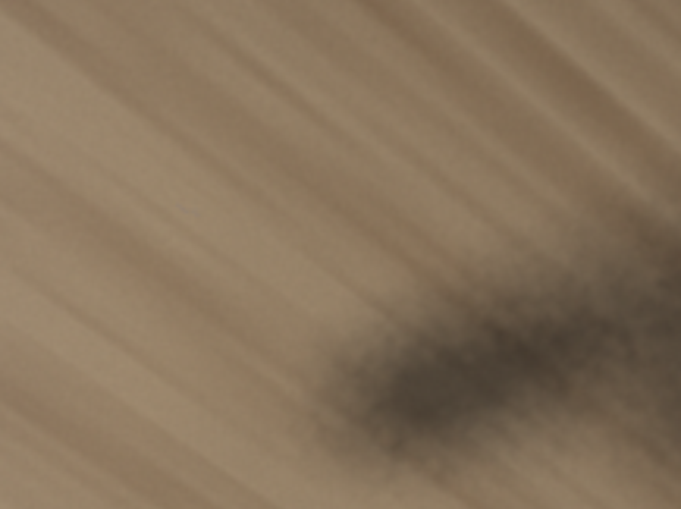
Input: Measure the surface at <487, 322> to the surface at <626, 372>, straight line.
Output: approx. 0.8 inches
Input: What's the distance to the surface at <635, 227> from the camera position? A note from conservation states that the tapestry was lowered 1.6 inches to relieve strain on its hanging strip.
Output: approx. 5.4 inches
